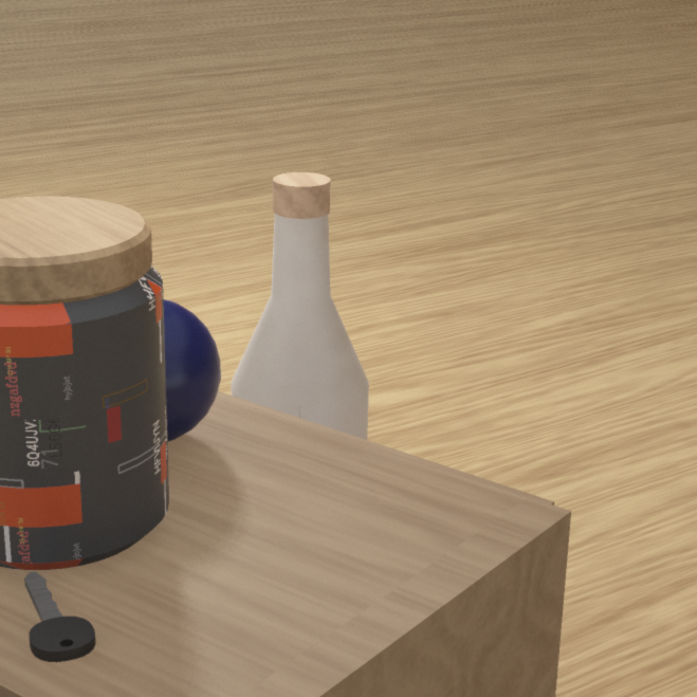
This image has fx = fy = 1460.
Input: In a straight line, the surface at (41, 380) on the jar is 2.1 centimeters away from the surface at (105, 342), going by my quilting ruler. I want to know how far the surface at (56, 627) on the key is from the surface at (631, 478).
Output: Roughly 70.7 centimeters
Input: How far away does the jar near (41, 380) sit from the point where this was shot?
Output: Roughly 41.6 centimeters
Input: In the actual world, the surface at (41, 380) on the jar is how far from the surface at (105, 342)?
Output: 2.1 centimeters
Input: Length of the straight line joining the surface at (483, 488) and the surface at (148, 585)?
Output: Roughly 12.7 centimeters
